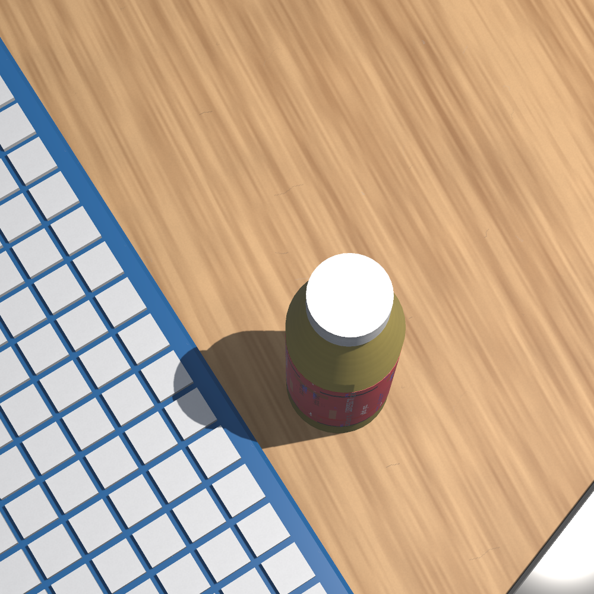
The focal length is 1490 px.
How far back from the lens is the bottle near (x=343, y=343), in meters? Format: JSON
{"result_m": 0.515}
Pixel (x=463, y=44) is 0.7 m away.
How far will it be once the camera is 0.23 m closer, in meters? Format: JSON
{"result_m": 0.47}
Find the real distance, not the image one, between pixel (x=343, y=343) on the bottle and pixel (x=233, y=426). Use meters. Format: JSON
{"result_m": 0.124}
